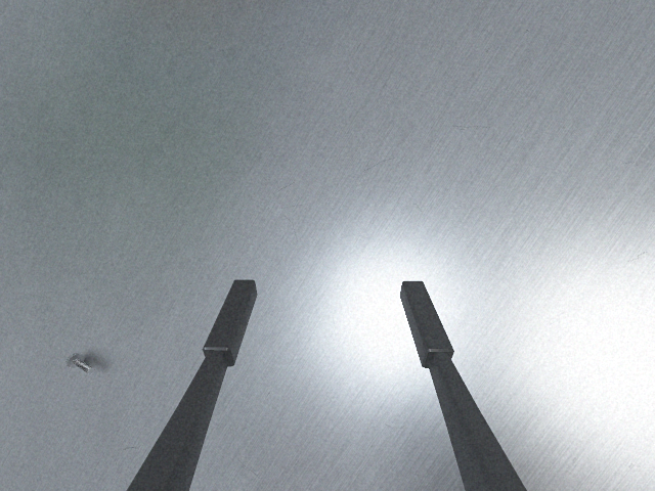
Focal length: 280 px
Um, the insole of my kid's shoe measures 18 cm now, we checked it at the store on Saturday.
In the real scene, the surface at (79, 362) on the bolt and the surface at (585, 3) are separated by 32.5 cm, point to point.
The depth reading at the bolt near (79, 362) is 19.1 cm.
